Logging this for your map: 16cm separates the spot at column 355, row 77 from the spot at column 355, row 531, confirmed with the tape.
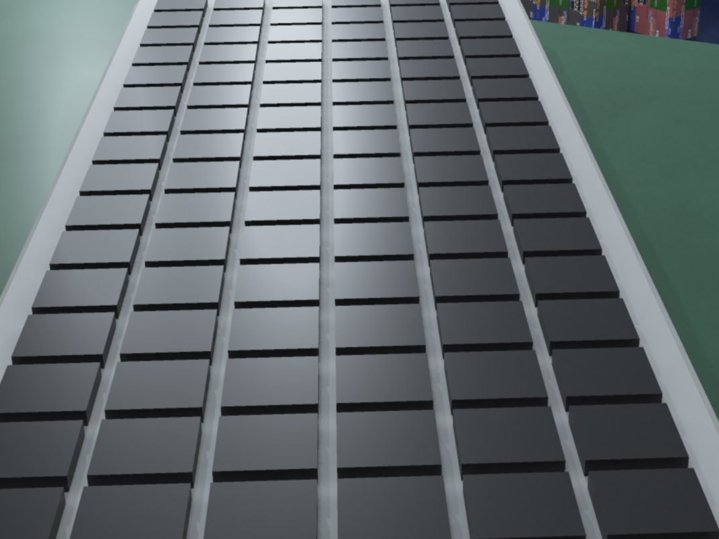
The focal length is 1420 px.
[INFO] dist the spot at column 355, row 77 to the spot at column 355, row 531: 16cm
